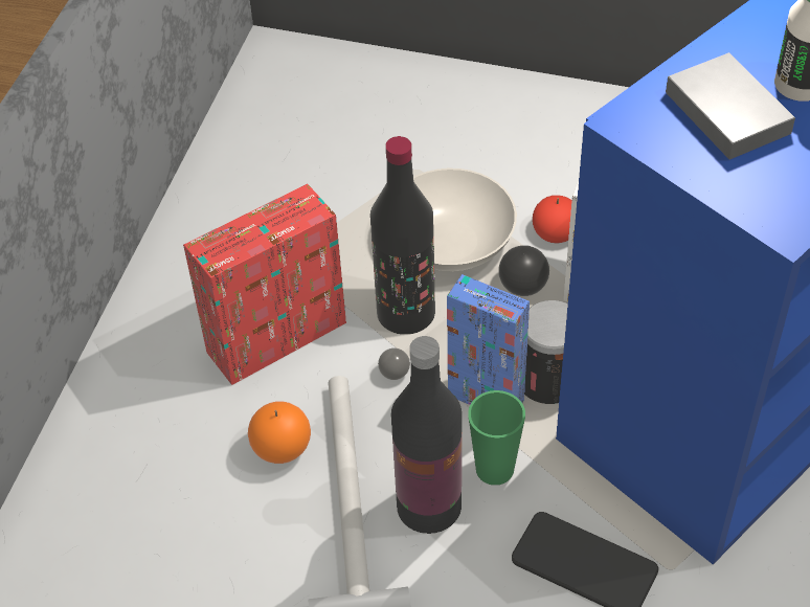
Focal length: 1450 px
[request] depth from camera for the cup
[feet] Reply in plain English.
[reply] Maybe 5.6 feet.
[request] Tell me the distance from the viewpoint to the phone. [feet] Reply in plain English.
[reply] The phone sits about 5.4 feet away.
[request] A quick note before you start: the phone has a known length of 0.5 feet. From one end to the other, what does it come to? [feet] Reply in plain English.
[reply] It's 0.5 feet, as stated.
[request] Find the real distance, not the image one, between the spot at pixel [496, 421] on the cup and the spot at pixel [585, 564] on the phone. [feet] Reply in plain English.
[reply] Straight line: 0.6 feet.
